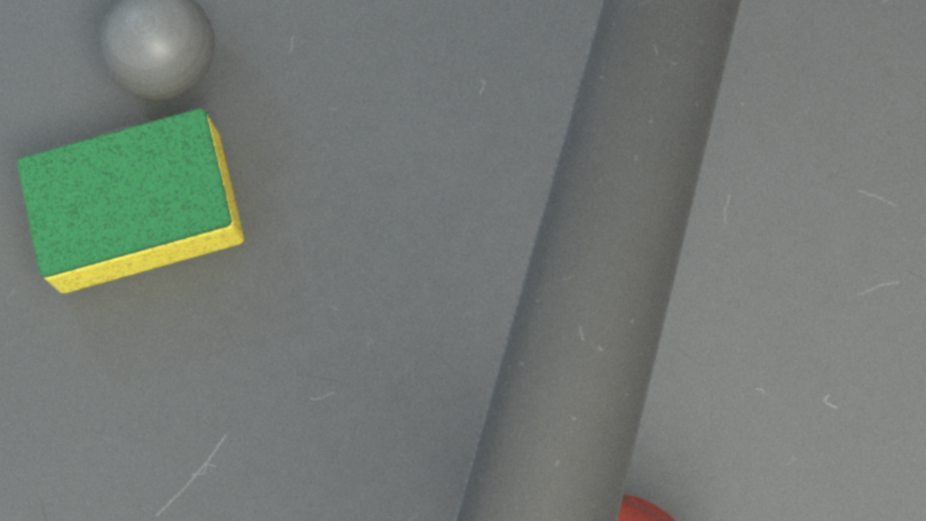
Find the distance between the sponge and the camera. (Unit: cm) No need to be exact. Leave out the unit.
97
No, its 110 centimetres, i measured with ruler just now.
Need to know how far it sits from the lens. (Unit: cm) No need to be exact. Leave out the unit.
110
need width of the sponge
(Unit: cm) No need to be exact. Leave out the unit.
8
